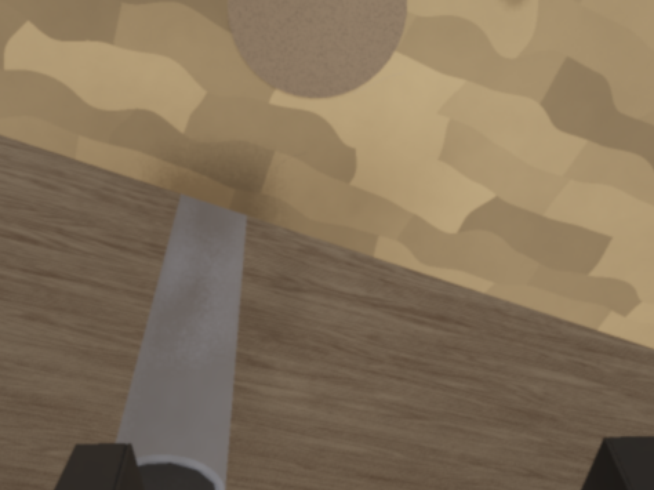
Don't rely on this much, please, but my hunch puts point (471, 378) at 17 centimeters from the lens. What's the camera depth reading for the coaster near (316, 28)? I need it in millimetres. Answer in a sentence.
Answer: It's roughly 294 mm from the lens.
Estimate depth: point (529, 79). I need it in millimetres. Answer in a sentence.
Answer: The camera is 320 mm from point (529, 79).
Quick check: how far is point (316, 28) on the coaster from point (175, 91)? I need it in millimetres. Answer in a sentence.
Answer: My estimate is 78 mm.
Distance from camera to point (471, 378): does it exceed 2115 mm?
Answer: Nope.
